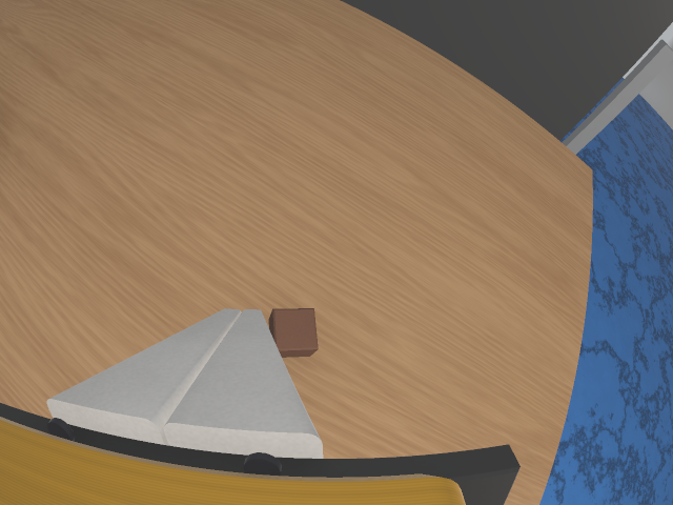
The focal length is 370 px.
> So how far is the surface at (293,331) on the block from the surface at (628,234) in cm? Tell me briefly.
Roughly 202.8 cm.
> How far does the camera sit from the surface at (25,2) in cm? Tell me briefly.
23.3 cm or so.
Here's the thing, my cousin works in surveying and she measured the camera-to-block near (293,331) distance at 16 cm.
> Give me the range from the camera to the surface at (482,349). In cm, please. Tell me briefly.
20.4 cm from the camera.
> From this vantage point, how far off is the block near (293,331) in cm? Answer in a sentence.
It's 16 cm.
